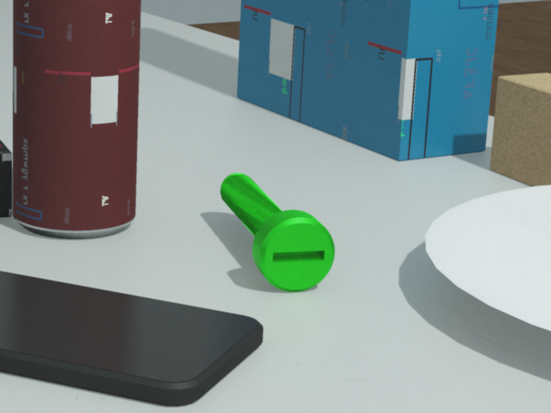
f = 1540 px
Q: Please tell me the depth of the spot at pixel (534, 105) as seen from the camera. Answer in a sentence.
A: The camera sees the spot at pixel (534, 105) at a depth of 760 millimeters.
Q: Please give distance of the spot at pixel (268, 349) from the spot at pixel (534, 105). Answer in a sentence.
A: The straight-line distance between the spot at pixel (268, 349) and the spot at pixel (534, 105) is 276 millimeters.
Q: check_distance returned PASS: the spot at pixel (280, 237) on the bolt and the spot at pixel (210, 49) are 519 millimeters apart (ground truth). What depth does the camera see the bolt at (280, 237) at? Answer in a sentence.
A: In camera coordinates, the bolt at (280, 237) has a depth of 588 millimeters.
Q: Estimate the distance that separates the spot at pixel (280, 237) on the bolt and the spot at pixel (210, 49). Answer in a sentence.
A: As the crow flies, the spot at pixel (280, 237) on the bolt to the spot at pixel (210, 49) is 519 millimeters.
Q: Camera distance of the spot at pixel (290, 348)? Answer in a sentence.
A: The spot at pixel (290, 348) has a depth from the camera of 540 millimeters.
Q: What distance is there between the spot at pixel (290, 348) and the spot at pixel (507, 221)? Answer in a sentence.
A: In the real scene, the spot at pixel (290, 348) and the spot at pixel (507, 221) are separated by 157 millimeters, point to point.
